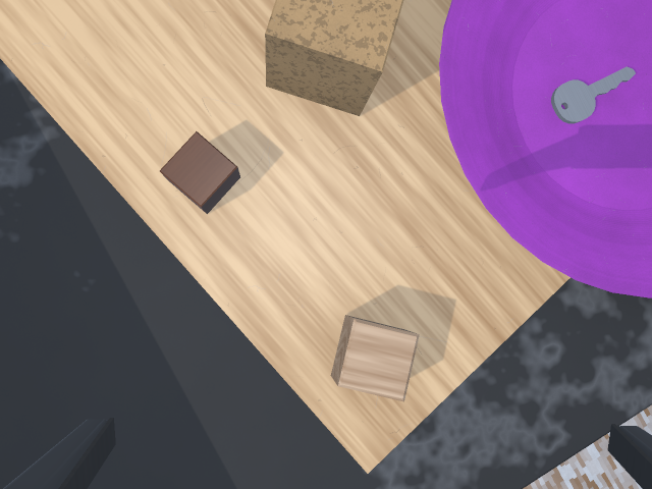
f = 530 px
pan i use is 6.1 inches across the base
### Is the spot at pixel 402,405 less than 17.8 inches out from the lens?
Yes.

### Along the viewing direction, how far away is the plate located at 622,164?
Approximately 12 inches.

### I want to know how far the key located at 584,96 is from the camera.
Approximately 11.9 inches.

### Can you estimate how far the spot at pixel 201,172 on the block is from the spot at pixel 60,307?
Approximately 4 inches.

